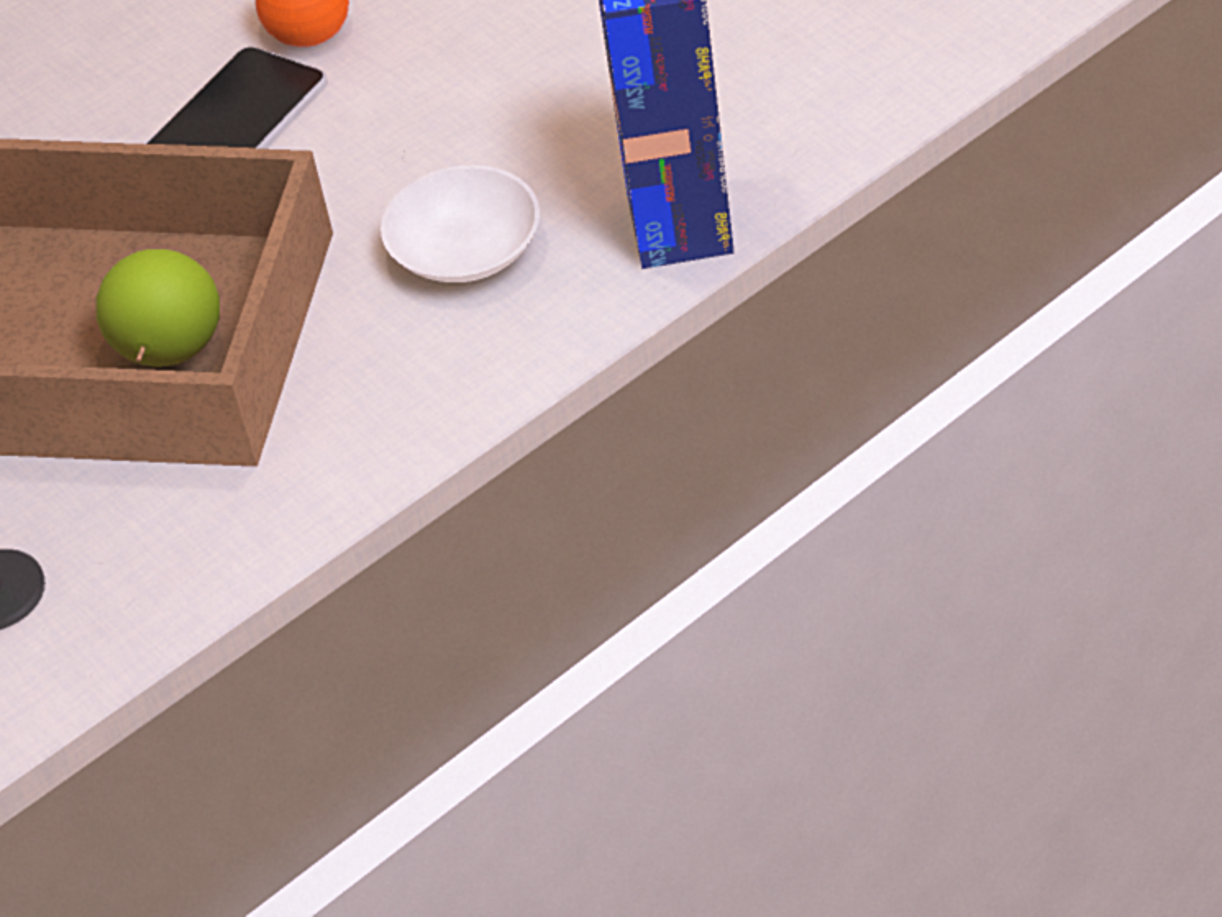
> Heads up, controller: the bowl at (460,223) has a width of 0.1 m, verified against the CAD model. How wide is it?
0.1 m
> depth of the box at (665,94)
1.7 m
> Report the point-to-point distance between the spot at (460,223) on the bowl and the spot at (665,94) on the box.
0.21 m
